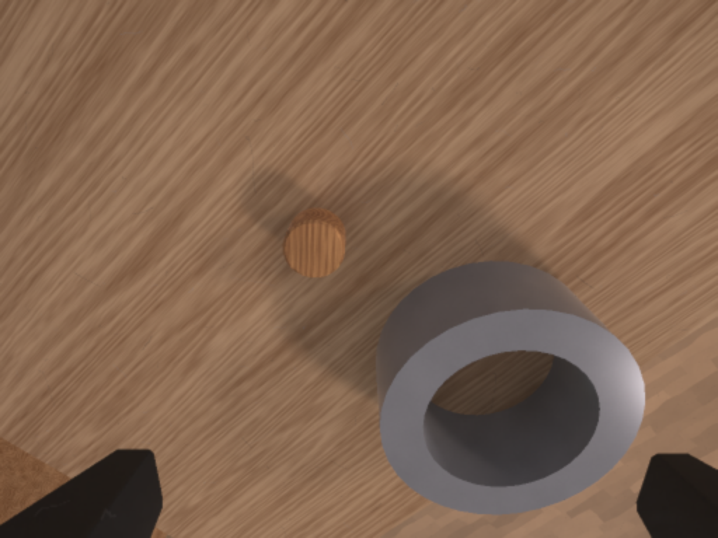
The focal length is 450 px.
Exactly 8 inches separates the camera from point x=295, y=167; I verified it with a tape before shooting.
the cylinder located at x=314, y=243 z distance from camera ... 8 inches
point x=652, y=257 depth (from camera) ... 9 inches
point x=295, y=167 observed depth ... 8 inches
